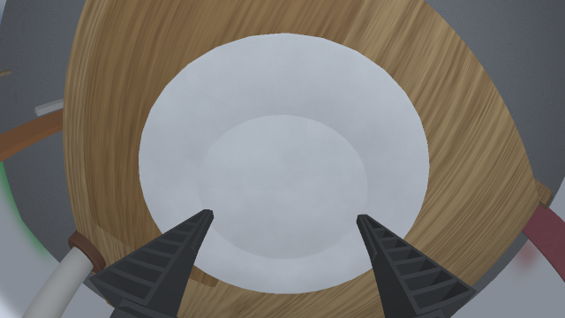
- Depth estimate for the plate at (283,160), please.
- 151 mm.
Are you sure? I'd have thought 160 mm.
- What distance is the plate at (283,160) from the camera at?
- 151 mm.
